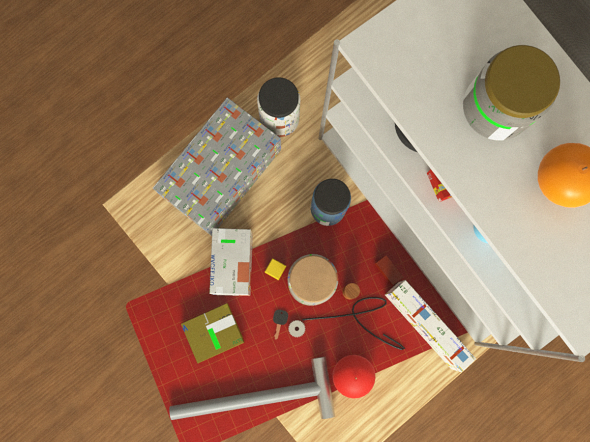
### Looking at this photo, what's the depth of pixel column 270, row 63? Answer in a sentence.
Relative to the camera, pixel column 270, row 63 sits at a depth of 91.3 inches.

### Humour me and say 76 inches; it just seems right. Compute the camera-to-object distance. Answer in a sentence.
The camera is separated from pixel column 270, row 63 by 91.3 inches.

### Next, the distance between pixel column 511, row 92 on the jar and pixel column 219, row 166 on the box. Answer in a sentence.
The Euclidean distance from pixel column 511, row 92 on the jar to pixel column 219, row 166 on the box measures 25.5 inches.

